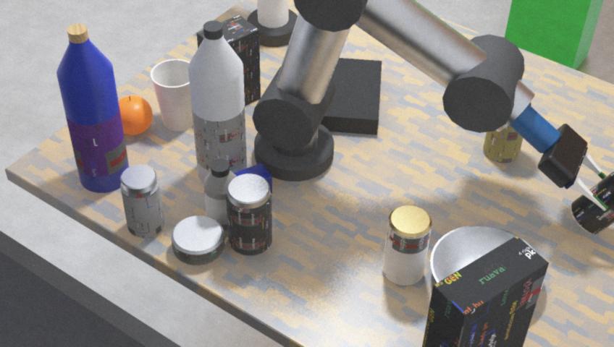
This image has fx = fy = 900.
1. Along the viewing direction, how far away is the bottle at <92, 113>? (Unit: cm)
Around 143 cm
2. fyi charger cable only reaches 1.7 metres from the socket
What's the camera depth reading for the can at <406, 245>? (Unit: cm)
Around 135 cm
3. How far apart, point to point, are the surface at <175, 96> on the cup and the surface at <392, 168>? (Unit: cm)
Around 41 cm
